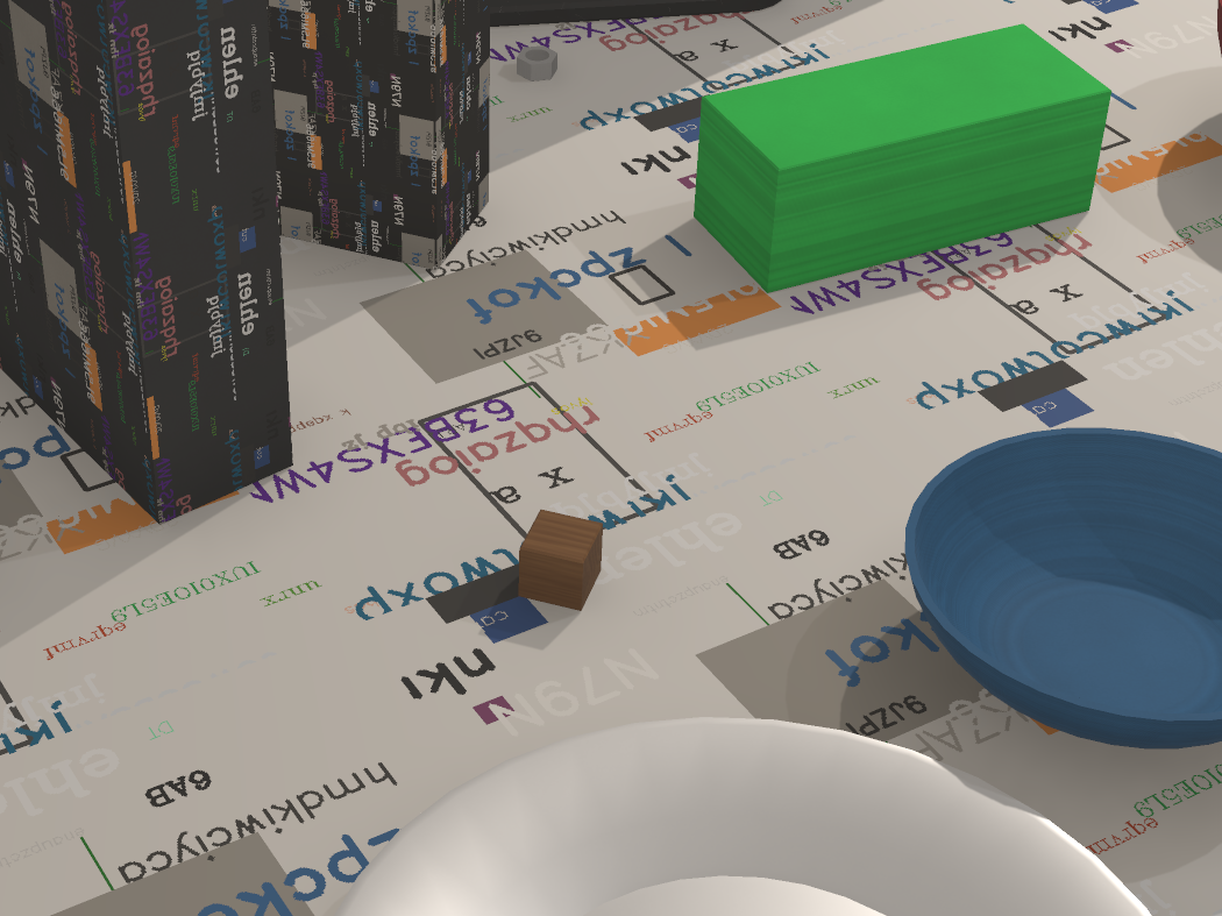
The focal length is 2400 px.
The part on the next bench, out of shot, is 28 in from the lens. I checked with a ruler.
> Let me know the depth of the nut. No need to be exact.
42 in
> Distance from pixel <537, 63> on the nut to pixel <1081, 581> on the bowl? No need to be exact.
15 in
